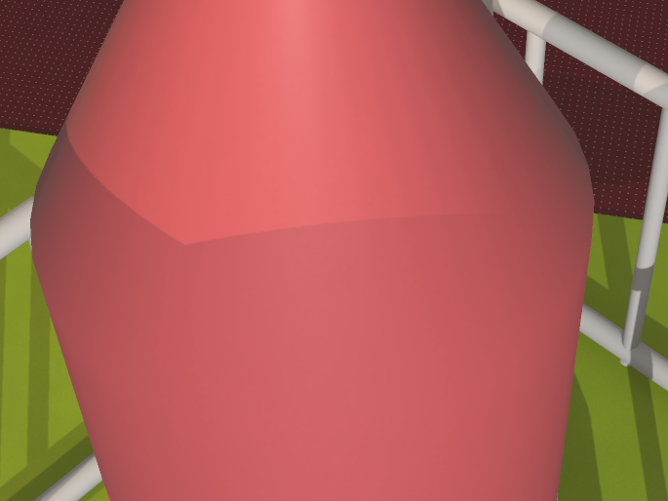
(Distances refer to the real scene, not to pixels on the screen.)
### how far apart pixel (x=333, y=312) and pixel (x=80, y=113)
4.9cm

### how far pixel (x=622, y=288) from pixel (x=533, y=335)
30.9cm

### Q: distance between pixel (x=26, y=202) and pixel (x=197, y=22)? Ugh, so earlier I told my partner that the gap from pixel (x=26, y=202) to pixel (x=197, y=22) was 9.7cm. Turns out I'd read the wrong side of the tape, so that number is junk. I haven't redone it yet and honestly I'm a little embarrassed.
20.2cm

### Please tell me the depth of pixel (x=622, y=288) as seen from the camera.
50.7cm

